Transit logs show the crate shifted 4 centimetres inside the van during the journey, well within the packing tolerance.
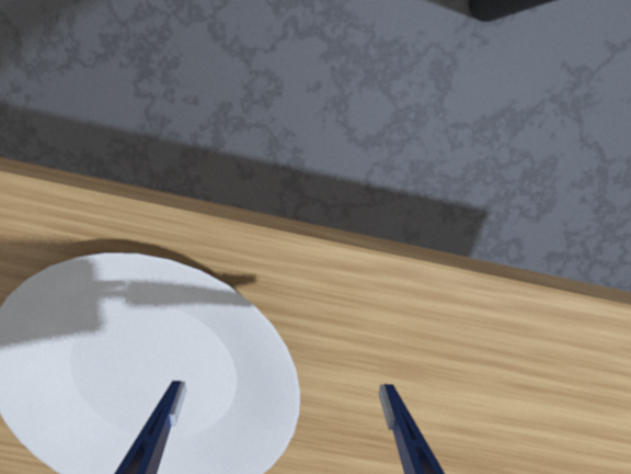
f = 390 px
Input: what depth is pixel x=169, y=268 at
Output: ~22.4 centimetres.
